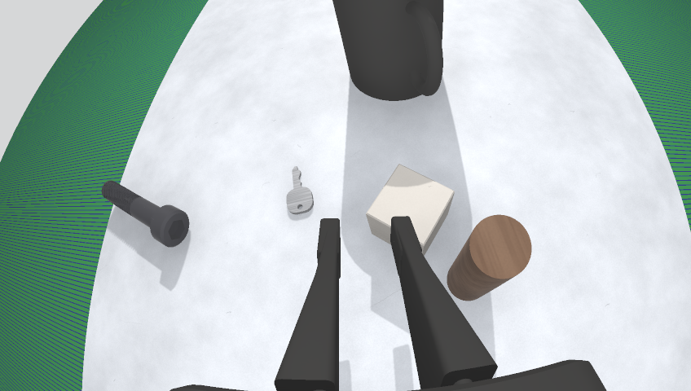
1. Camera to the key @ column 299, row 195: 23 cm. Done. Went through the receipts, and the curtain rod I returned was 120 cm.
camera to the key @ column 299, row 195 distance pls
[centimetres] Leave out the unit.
23
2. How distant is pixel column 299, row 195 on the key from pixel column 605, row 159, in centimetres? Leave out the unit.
24.6
